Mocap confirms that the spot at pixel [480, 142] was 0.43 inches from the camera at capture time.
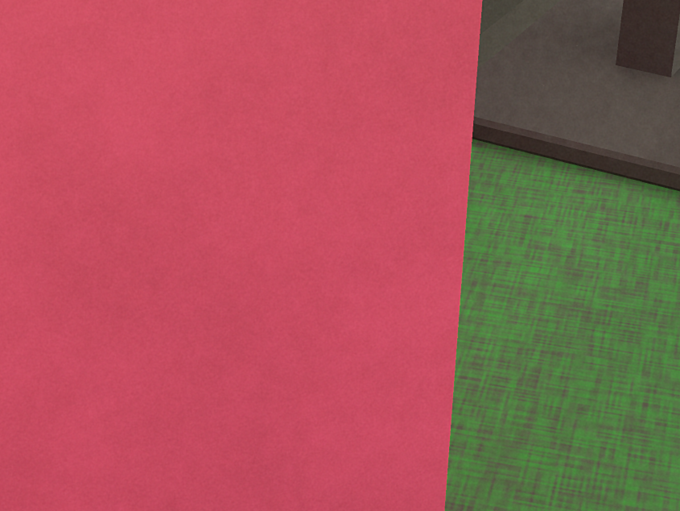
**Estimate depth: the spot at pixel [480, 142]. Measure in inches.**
0.43 inches can't be right. It looks like about 25.5 inches.

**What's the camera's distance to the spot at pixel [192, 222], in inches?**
roughly 10.9 inches

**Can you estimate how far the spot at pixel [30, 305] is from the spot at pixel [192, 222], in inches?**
roughly 1.2 inches

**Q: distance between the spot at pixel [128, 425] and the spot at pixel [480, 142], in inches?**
roughly 14.7 inches

